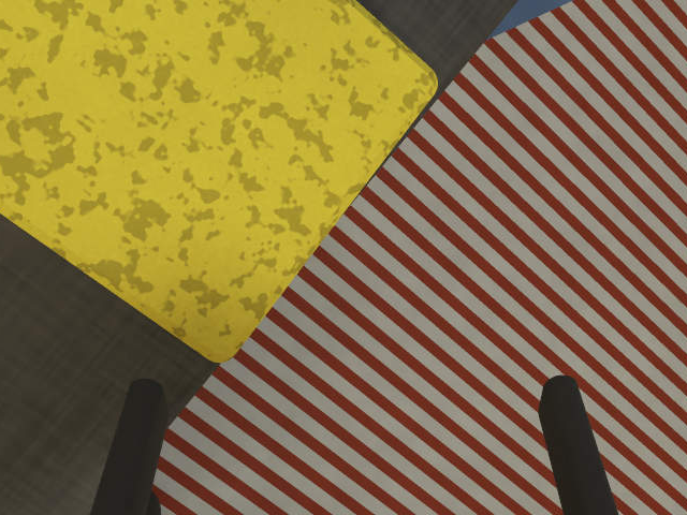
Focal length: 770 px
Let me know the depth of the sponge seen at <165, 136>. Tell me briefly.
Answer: I'd say 0.137 metres.
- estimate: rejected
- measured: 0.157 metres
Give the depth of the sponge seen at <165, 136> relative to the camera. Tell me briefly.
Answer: It's 0.157 metres away.
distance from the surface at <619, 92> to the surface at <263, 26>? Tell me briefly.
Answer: I get 1.342 metres.
